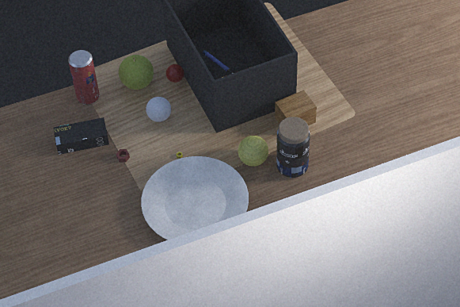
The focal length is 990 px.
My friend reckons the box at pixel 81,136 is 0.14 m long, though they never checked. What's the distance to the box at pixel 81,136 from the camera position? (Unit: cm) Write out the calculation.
True size ≈ 11.2 cm
Endpoints: (56, 140), (106, 130)
Size in the image = √((106 - 56)² + (140 - 130)²) = 51 px
Distance = focal length · true size / size in the image = 990 · 11.2 / 51 = 217.4 cm
